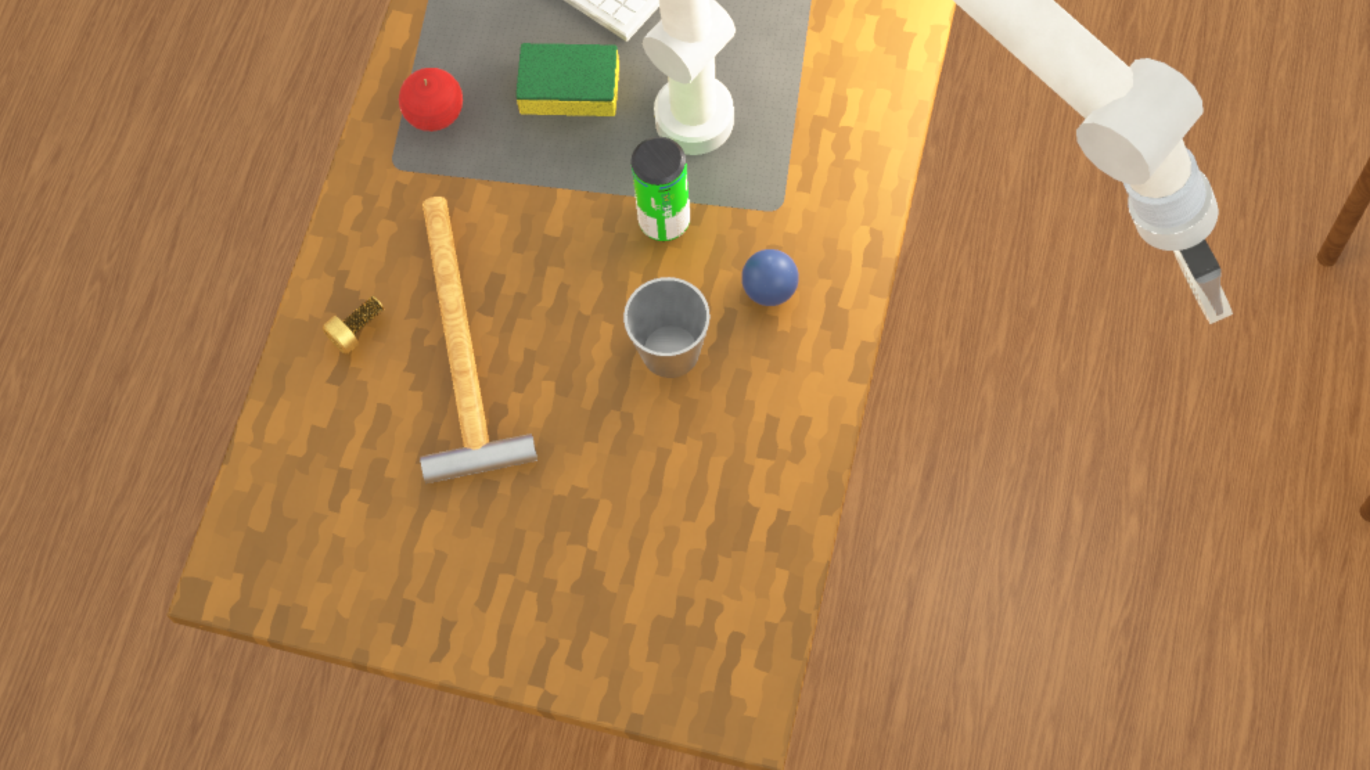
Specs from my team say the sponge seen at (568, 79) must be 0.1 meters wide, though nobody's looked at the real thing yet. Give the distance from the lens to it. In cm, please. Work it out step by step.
True size ≈ 10.3 cm
Opposite edges: (519, 78), (617, 80)
Apparent size = sqrt((617 - 519)^2 + (80 - 78)^2) = 98 px
Focal length ≈ 2110 px
Distance from the camera = focal length * true size / apparent size = 2110 * 10.3 / 98 = 221.8 cm
